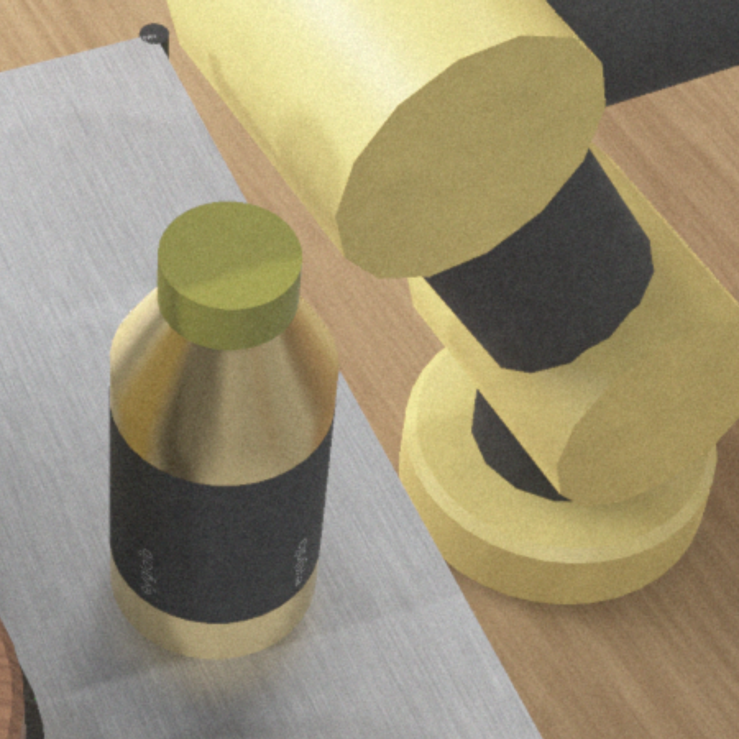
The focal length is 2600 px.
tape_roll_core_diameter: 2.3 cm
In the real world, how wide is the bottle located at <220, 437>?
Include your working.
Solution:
Depth ≈ 56.6 cm
Endpoints: (110, 430), (332, 430)
Size in pixels = 332 − 110 = 222 px
Real size = depth × size in pixels / focal length = 56.6 × 222 / 2600 = 4.8 cm
